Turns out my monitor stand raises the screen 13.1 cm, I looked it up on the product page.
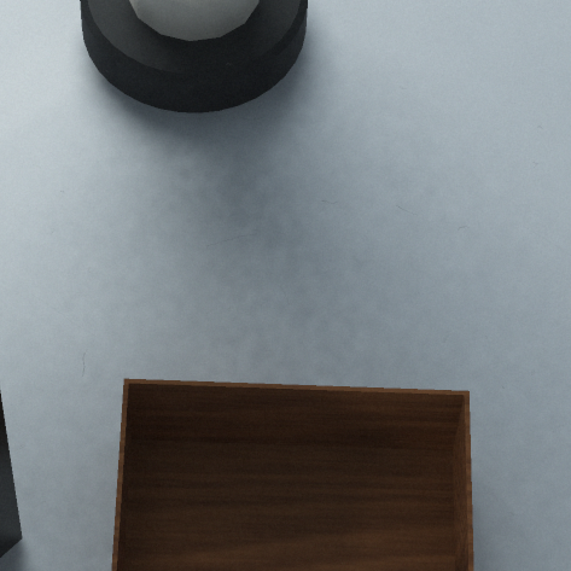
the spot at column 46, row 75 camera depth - 129 cm
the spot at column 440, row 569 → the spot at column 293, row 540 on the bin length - 7.4 cm
